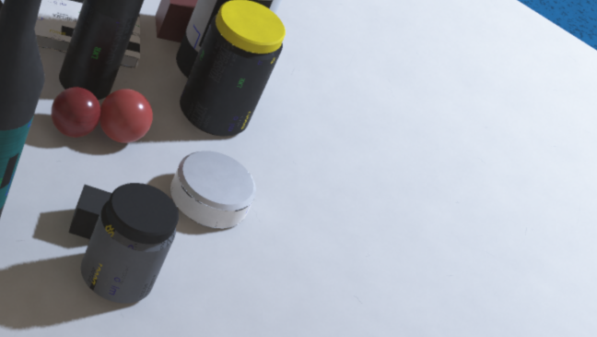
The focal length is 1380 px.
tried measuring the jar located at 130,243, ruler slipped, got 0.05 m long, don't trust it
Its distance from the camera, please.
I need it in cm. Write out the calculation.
Real size ≈ 11.3 cm
Endpoints: (107, 299), (152, 186)
Size in pixels = √((152 − 107)² + (299 − 186)²) = 122 px
Depth = focal length × real size / size in pixels = 1380 × 11.3 / 122 = 127.8 cm
